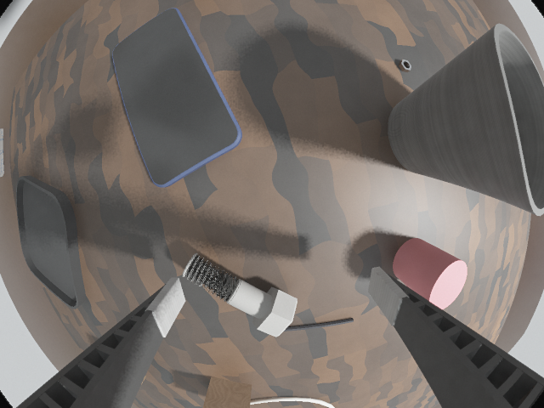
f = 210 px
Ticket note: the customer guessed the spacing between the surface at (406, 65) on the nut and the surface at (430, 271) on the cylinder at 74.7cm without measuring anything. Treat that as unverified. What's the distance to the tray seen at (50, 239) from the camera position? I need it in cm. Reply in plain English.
Maybe 14cm.
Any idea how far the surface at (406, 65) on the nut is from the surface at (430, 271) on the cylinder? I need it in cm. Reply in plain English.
Around 16cm.
